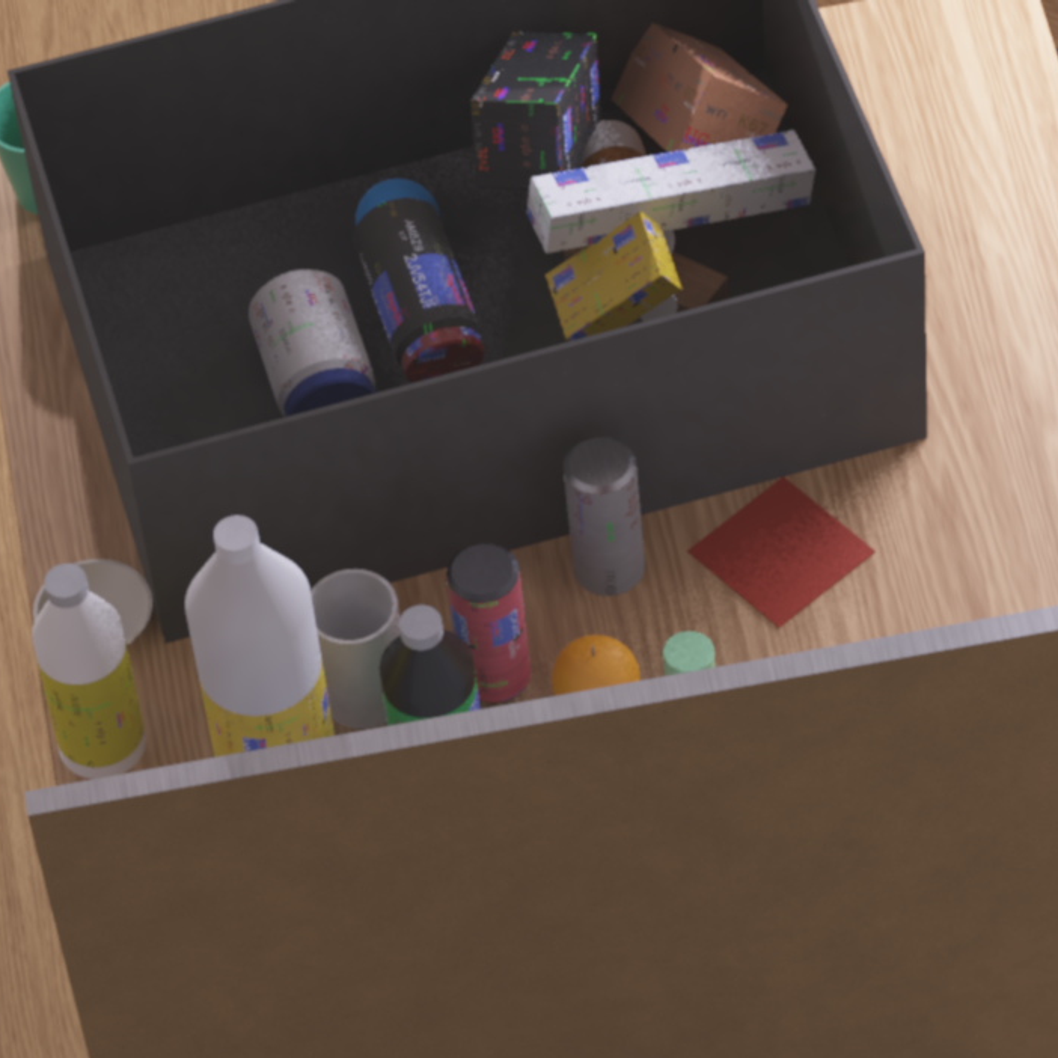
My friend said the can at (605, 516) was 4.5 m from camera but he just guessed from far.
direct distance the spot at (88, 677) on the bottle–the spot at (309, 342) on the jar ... 0.4 m
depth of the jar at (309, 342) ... 4.1 m
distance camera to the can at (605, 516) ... 4 m
